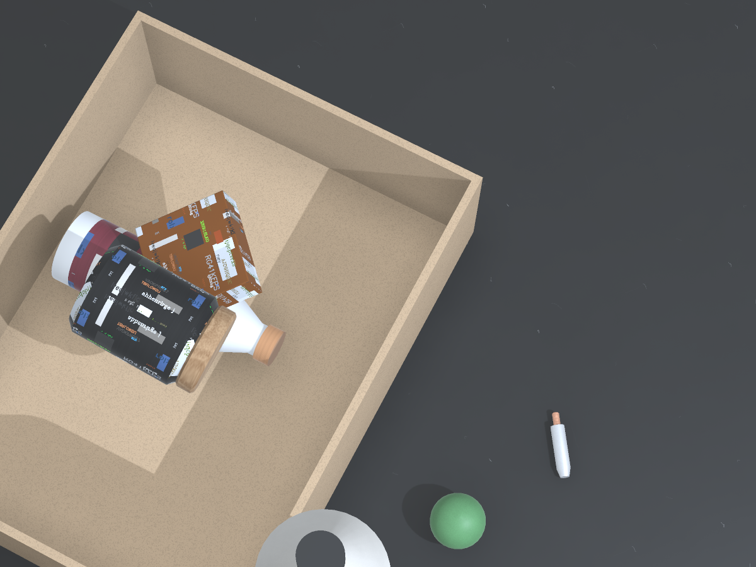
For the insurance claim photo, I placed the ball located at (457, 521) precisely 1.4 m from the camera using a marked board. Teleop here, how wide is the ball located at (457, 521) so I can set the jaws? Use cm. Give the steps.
Depth ≈ 140.0 cm (given)
Endpoints: (429, 521), (485, 521)
Size in pixels = 485 - 429 = 56 px
Focal length ≈ 1850 px
Actual size = depth · size in pixels / focal length = 140.0 · 56 / 1850 = 4.2 cm
